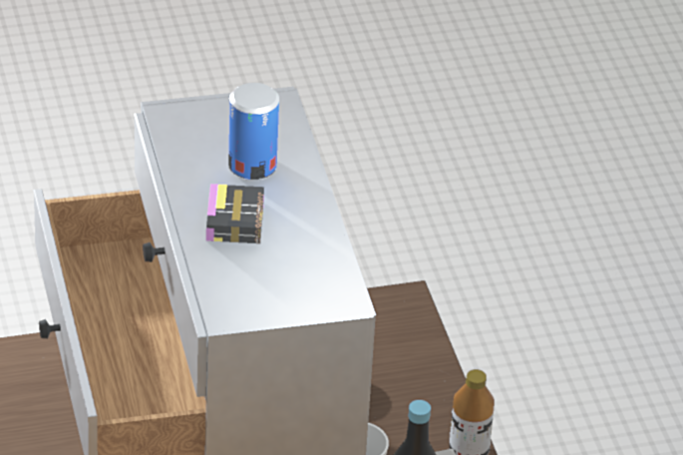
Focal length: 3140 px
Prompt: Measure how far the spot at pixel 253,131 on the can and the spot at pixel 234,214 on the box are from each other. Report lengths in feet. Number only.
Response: 0.4

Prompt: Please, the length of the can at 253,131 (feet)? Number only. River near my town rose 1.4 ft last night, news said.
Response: 0.4

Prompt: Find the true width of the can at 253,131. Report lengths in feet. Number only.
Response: 0.2

